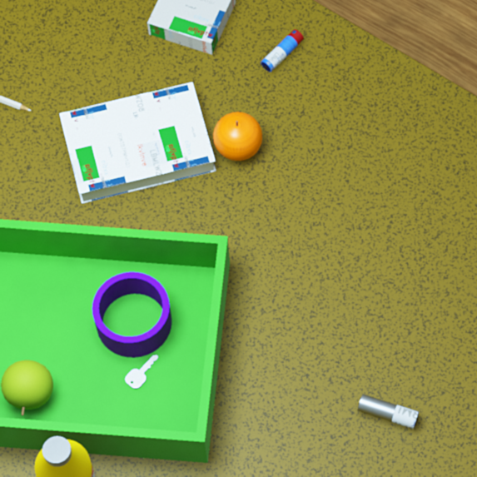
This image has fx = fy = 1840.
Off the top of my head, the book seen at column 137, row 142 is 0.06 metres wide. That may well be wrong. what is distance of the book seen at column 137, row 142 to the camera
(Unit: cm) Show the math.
True size ≈ 12.2 cm
Edge pixels: (127, 97), (149, 186)
Size in pixels = sqrt((149 - 127)^2 + (186 - 97)^2) = 92 px
Depth = focal length * true size / size in pixels = 1840 * 12.2 / 92 = 244.0 cm
